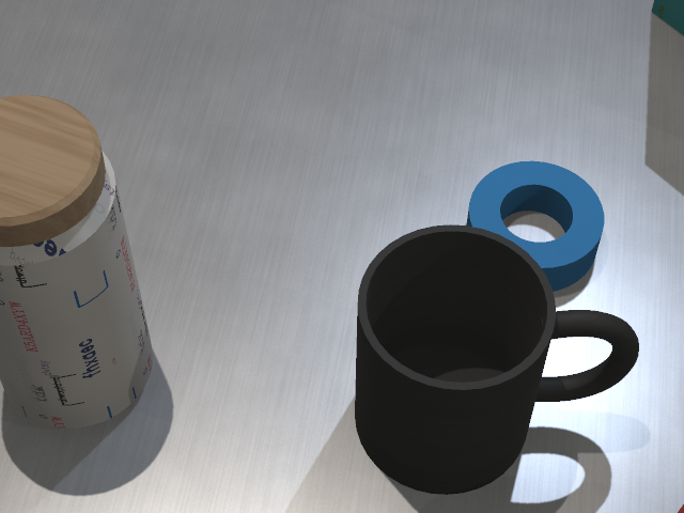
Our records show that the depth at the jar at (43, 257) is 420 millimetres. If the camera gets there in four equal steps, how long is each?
That comes to 105 millimetres.
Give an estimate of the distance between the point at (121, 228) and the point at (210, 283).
111 millimetres
